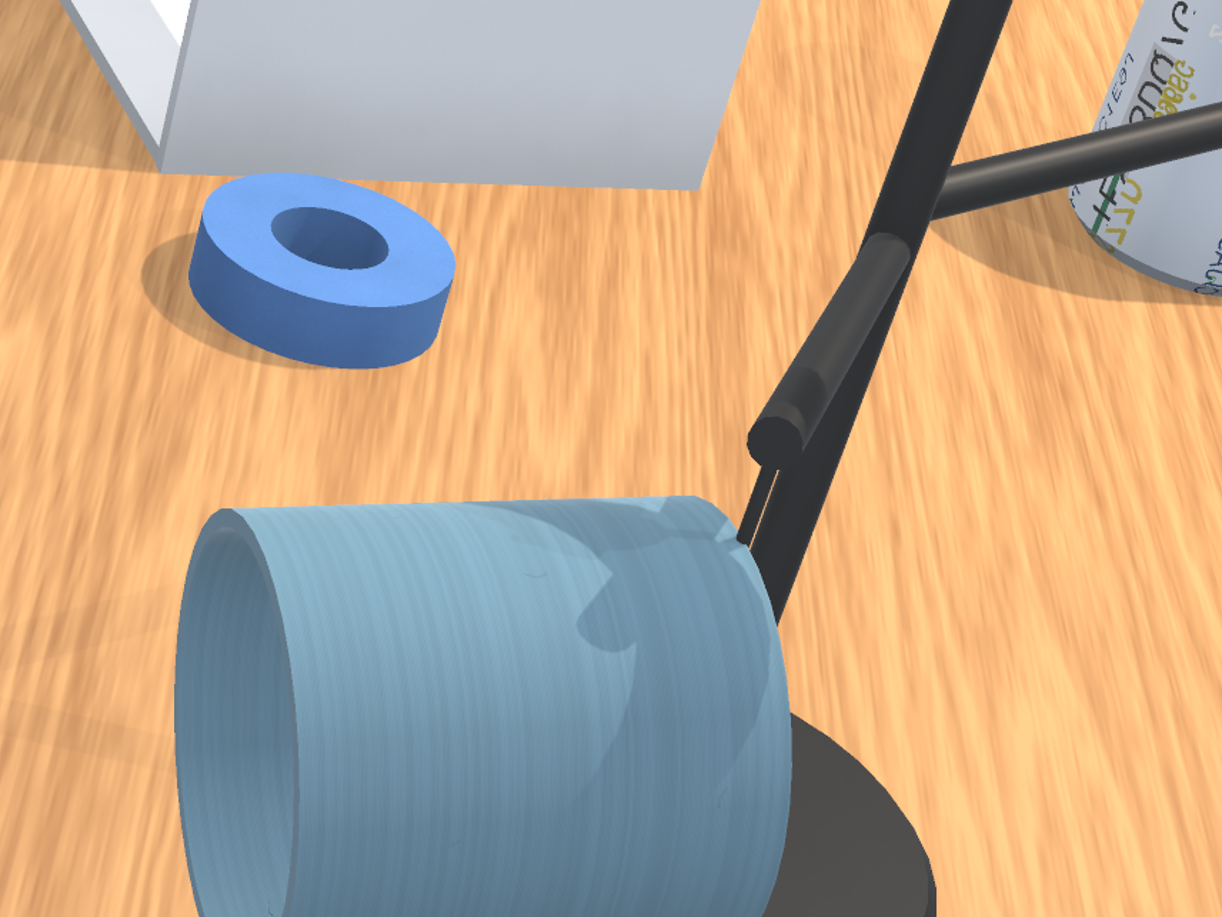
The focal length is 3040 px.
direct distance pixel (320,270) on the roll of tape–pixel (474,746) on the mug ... 357 mm
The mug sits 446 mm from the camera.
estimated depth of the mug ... 446 mm
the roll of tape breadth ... 67 mm
